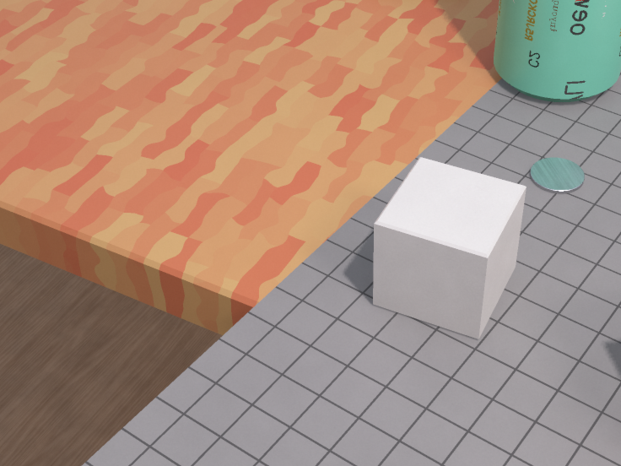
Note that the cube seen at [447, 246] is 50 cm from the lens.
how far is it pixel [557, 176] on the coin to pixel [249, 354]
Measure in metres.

I get 0.23 m.

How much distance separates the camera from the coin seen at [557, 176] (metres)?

That's 0.627 m.

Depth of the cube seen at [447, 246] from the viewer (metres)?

The camera is 0.5 m from the cube seen at [447, 246].

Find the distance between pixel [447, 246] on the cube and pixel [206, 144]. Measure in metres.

Straight line: 0.225 m.

